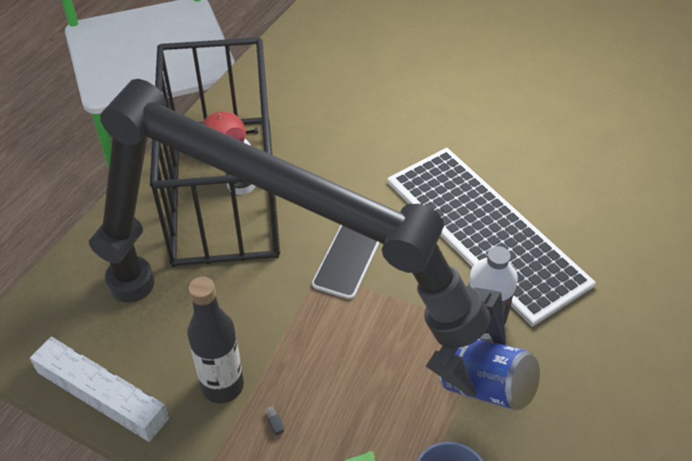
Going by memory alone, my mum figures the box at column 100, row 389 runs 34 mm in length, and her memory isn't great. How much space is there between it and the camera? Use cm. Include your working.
True size ≈ 20.9 cm
Opposite edges: (38, 349), (161, 426)
Apparent size = √((161 − 38)² + (426 − 349)²) = 145 px
Focal length ≈ 840 px
Distance = focal length × true size / apparent size = 840 × 20.9 / 145 = 121.1 cm
